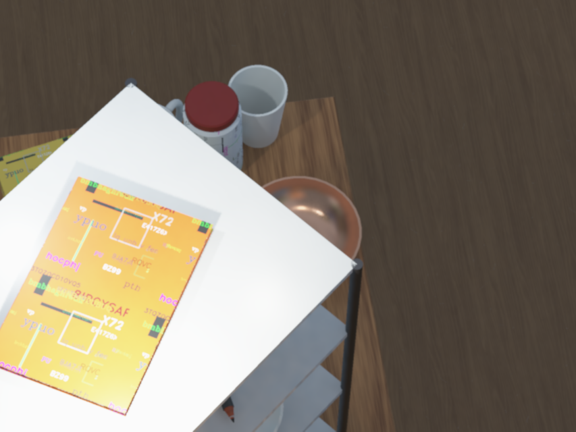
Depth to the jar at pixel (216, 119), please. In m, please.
2.29
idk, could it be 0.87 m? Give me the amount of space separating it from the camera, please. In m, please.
2.29
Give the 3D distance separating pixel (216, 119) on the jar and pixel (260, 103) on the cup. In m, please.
0.17
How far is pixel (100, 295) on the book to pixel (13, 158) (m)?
0.58
